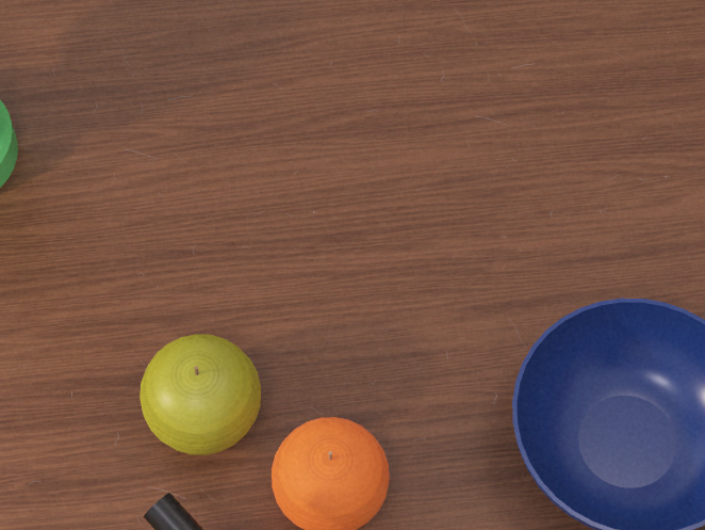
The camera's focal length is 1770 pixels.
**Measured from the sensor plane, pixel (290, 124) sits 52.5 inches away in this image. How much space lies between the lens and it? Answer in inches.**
52.5 inches.

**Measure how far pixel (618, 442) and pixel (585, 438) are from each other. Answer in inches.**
0.9 inches.

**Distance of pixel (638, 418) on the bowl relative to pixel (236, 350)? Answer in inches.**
11.2 inches.

